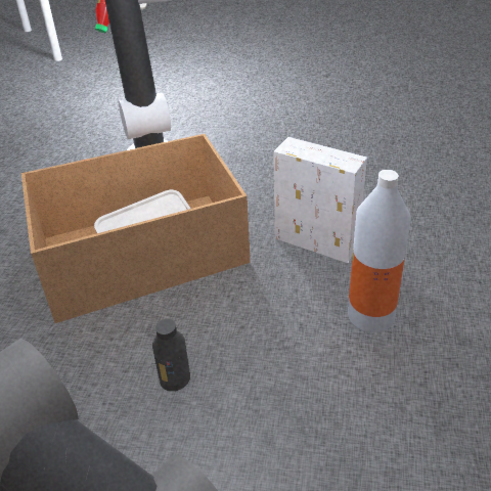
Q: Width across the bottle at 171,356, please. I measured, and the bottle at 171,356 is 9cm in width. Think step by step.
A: True span ~ 9.0 cm (from the question)
Answer: 9.0 cm
